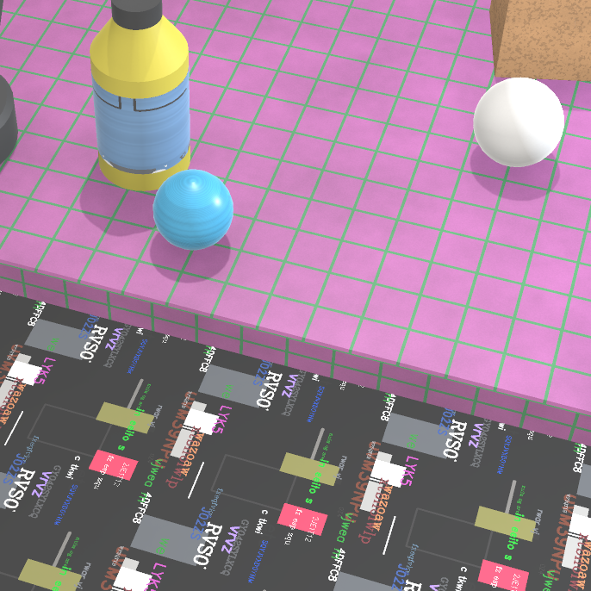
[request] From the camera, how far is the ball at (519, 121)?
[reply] approx. 89.7 centimeters
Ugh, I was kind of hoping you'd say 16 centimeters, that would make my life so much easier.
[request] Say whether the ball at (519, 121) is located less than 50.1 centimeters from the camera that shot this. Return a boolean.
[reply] false
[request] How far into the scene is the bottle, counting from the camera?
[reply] approx. 86.6 centimeters
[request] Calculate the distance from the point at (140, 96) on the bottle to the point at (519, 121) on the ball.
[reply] approx. 23.5 centimeters
